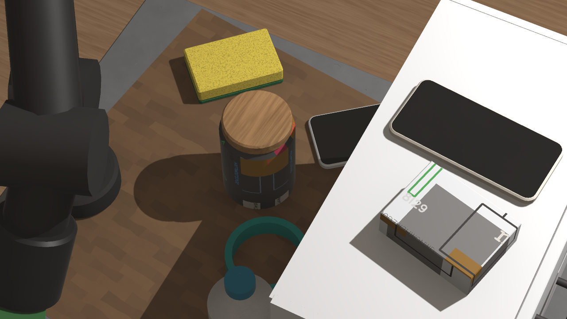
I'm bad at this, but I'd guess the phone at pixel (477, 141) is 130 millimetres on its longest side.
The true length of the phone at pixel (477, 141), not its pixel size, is 145 millimetres.
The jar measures 80 millimetres across.
